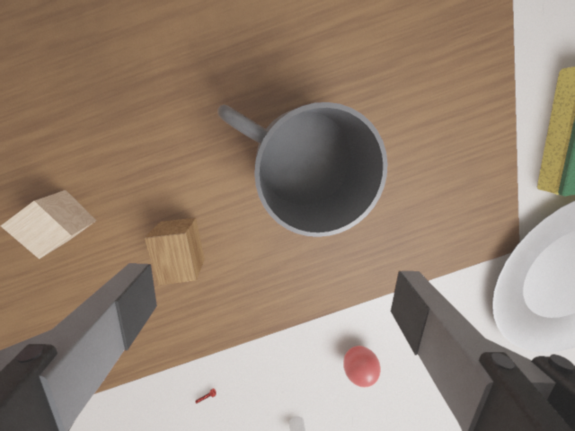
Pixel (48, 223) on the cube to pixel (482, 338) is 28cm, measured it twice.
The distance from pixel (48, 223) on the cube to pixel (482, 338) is 28cm.
